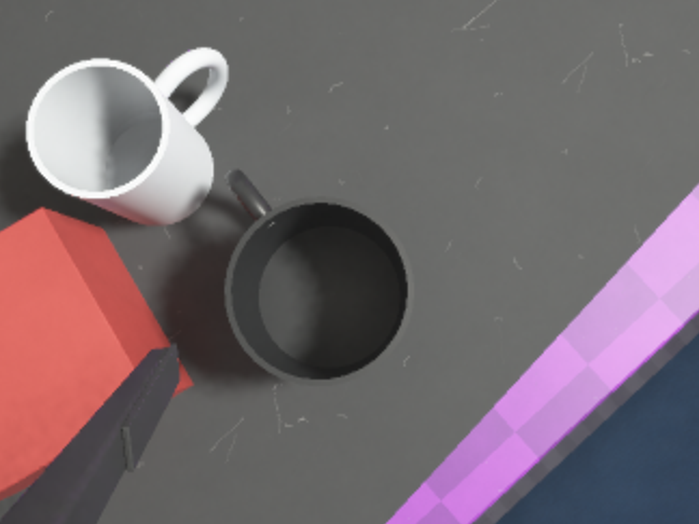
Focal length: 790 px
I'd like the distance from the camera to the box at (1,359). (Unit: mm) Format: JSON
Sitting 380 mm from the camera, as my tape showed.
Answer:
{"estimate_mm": 380}
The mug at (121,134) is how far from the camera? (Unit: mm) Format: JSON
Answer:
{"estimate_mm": 475}
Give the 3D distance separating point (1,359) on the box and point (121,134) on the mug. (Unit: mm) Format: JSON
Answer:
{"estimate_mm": 157}
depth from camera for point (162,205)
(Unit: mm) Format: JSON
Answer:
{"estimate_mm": 424}
